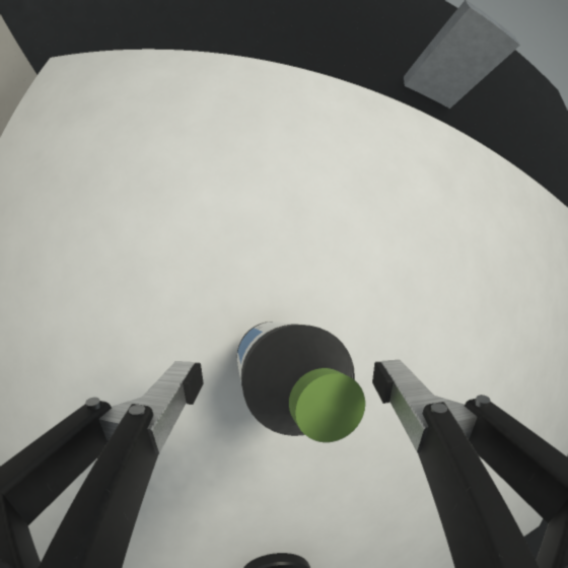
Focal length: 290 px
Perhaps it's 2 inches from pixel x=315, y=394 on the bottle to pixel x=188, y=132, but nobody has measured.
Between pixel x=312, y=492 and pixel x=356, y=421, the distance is 9 inches.
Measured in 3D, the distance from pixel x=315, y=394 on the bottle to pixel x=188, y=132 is 12 inches.
